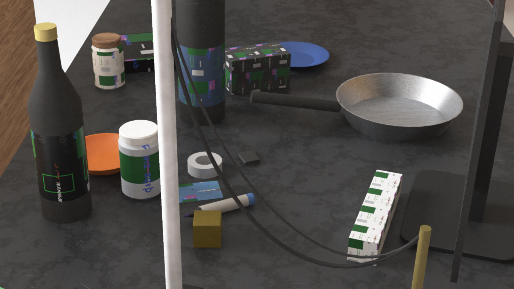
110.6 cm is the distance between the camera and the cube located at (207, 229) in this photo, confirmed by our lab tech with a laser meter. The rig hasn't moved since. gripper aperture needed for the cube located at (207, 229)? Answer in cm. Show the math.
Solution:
Depth = 110.6 cm (from the question)
Edge pixels: (192, 229), (221, 229)
Apparent size = 221 - 192 = 29 px
Focal length ≈ 770 px
Actual size = depth * apparent size / focal length = 110.6 * 29 / 770 = 4.2 cm
